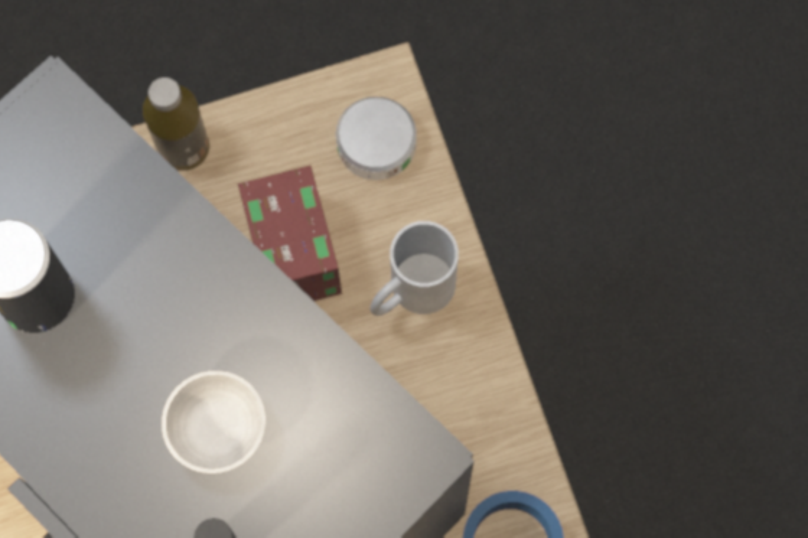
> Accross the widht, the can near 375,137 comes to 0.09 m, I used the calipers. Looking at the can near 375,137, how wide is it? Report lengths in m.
0.09 m.
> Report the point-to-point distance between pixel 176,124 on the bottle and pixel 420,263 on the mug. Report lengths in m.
0.31 m.
